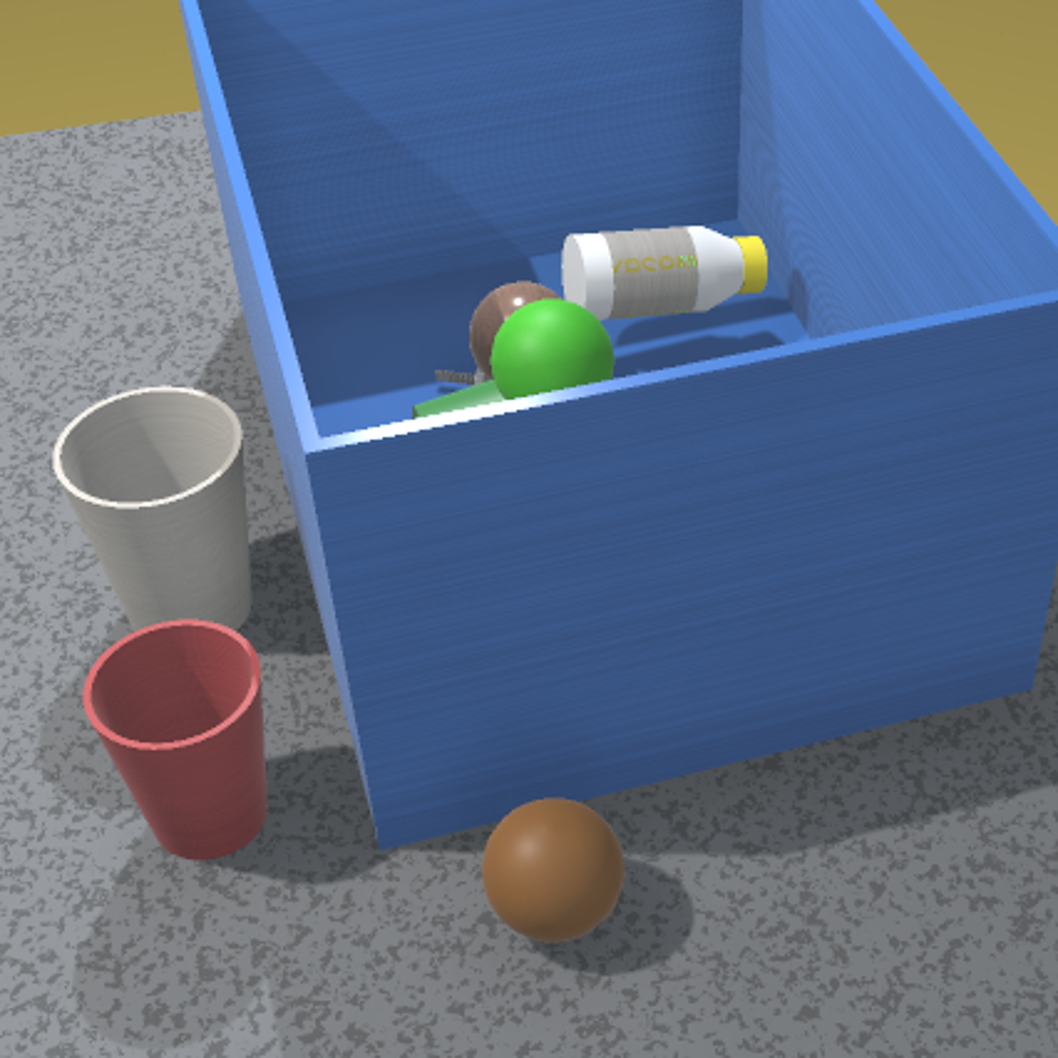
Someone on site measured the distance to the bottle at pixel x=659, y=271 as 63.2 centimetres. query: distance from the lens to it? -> 63.2 centimetres
